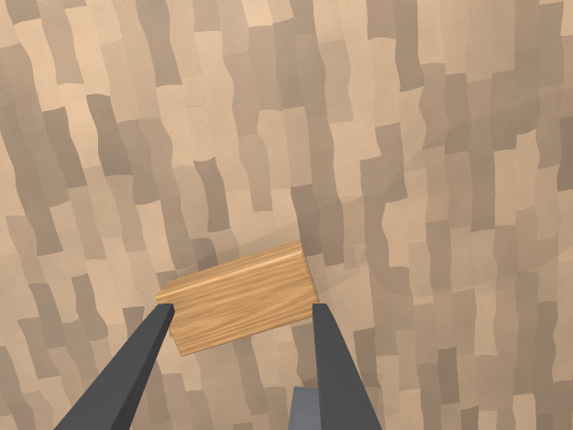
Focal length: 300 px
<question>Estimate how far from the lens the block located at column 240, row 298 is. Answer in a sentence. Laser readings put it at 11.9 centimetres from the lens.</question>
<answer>The depth of the block located at column 240, row 298 is 11.9 centimetres.</answer>
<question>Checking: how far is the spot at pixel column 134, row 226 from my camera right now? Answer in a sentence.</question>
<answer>In camera coordinates, the spot at pixel column 134, row 226 has a depth of 13.1 centimetres.</answer>
